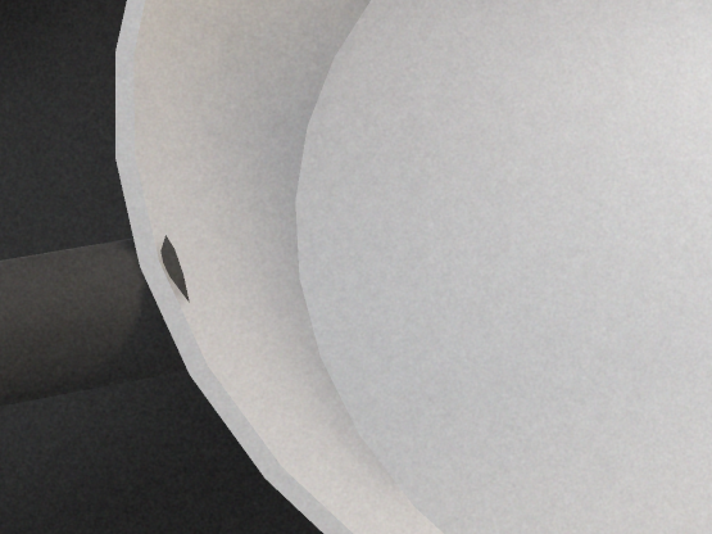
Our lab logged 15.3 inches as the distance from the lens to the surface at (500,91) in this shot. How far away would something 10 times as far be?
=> 153 inches
